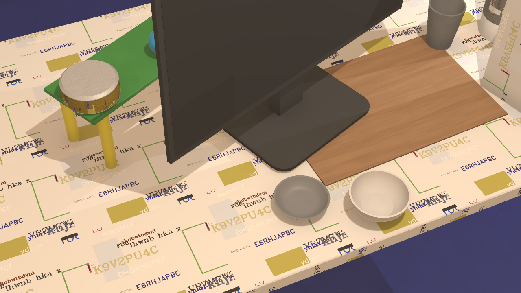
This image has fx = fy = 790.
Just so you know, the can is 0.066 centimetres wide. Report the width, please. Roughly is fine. I think there's been a mix-up: it looks like 8 centimetres, not 0.066 centimetres.
